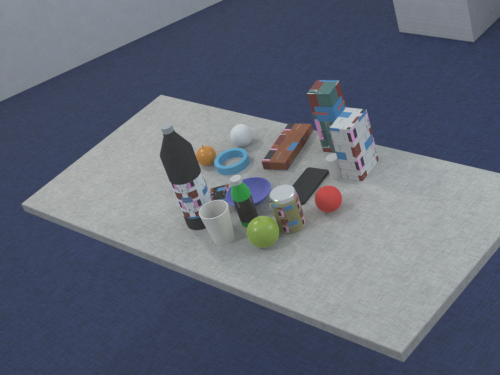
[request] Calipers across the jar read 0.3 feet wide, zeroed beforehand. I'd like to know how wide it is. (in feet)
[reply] 0.3 feet
